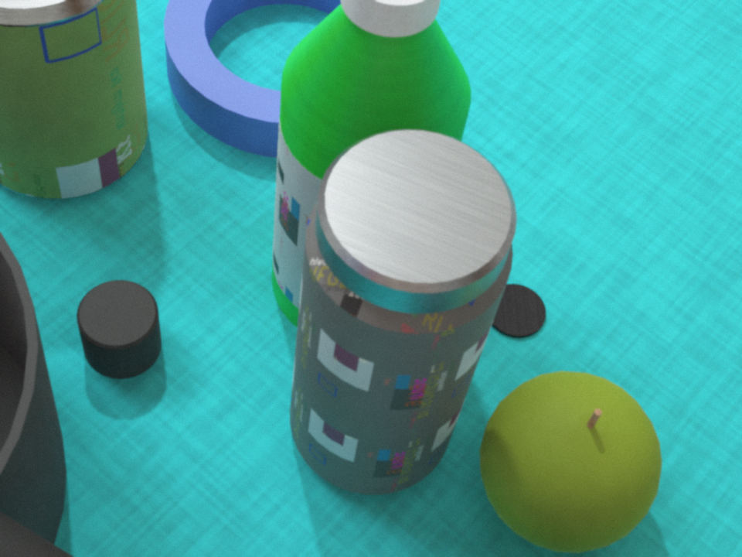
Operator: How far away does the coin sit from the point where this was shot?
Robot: 0.491 m
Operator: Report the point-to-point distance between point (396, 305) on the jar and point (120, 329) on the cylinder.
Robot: 0.15 m
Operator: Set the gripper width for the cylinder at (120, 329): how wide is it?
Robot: 0.029 m
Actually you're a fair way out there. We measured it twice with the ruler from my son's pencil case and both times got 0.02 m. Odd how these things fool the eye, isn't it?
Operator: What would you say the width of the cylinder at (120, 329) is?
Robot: 0.02 m
